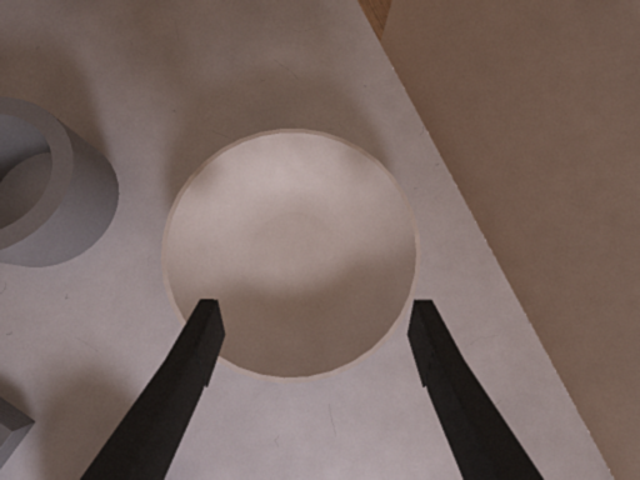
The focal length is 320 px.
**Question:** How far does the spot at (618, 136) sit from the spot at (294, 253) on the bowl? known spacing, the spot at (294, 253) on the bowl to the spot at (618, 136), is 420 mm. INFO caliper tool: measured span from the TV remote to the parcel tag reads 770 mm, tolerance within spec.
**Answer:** 420 mm

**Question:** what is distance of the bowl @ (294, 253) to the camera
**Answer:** 270 mm

